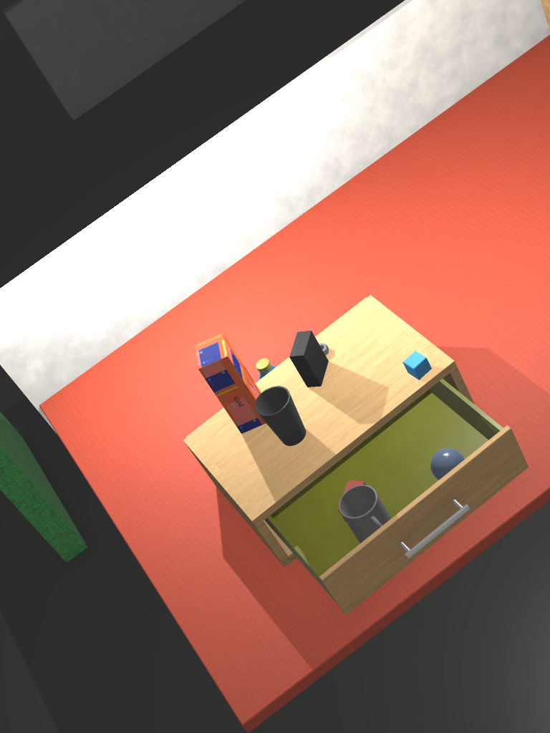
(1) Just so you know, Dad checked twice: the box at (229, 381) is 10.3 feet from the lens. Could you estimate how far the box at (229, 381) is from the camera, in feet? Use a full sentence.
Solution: The camera is separated from the box at (229, 381) by 10.3 feet.
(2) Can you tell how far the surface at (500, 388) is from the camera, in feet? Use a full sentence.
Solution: Along the camera's viewing axis, the surface at (500, 388) is 10.8 feet out.
